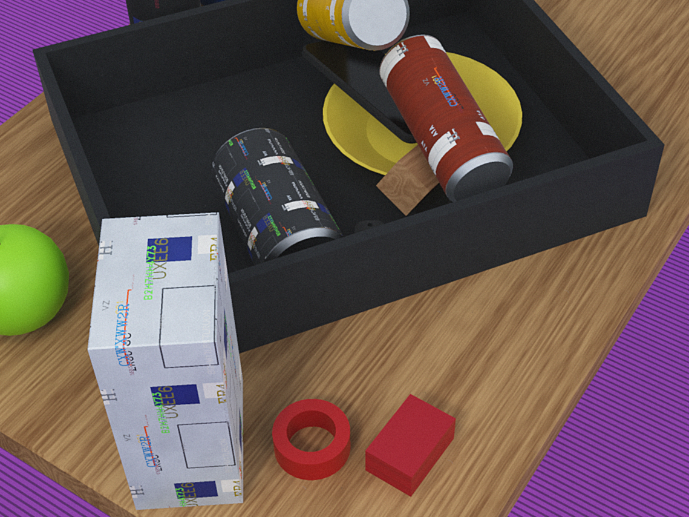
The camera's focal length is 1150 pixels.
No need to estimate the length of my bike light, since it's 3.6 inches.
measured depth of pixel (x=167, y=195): 35.8 inches
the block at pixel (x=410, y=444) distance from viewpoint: 28.6 inches
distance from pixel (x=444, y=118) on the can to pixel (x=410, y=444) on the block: 9.6 inches
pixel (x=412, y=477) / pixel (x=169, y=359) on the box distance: 7.4 inches
